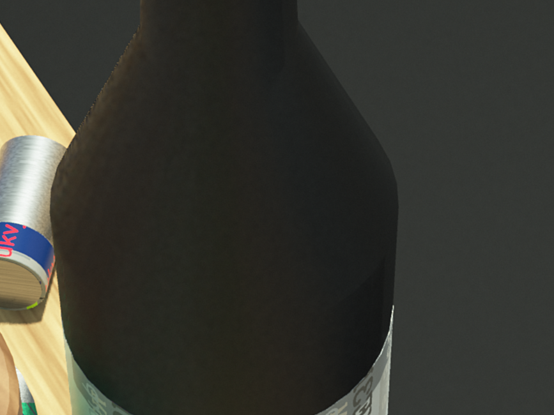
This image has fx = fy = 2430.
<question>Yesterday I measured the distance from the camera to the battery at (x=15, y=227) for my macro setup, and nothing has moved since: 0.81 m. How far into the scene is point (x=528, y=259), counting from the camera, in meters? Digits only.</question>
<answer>1.7</answer>
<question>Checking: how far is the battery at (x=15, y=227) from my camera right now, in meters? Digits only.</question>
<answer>0.81</answer>
